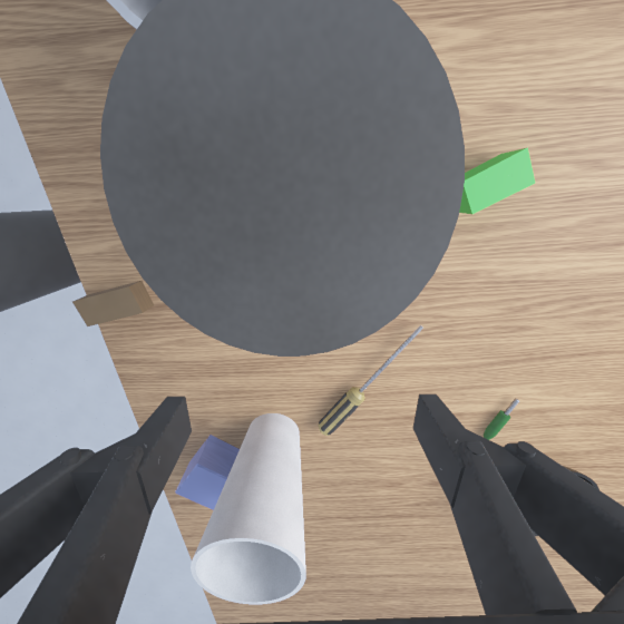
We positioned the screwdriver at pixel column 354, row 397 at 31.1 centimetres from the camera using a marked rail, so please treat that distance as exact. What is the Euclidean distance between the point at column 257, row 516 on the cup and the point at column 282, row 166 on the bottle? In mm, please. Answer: I get 265 millimeters.
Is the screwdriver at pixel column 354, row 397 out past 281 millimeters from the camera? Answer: yes
